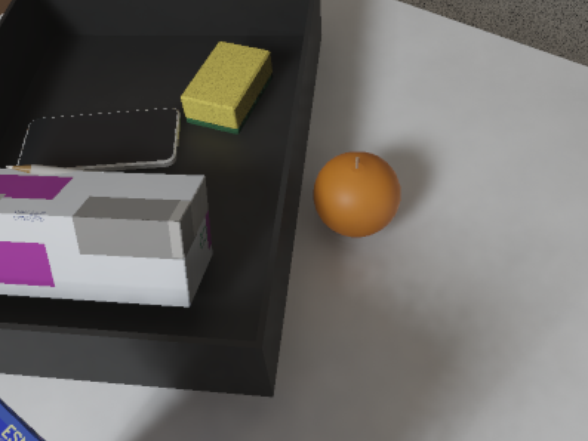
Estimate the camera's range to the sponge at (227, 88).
The sponge at (227, 88) sits about 0.605 m away.
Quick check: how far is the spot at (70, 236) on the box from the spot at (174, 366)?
It comes to 0.116 m.
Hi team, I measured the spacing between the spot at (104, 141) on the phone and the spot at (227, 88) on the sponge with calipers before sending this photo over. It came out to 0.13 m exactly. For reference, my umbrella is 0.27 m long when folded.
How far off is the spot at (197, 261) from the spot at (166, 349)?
It comes to 0.092 m.
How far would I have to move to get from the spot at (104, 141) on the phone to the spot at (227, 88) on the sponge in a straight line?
From what you told me, 0.13 m.
